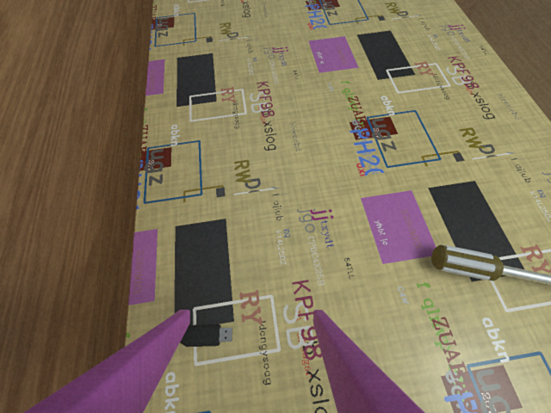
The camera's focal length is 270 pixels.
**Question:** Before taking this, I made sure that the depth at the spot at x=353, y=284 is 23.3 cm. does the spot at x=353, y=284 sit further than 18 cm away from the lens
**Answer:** Yes.

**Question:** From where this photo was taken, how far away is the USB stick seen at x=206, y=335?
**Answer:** Seen from the camera, the USB stick seen at x=206, y=335 lies at a depth of 21.2 cm.

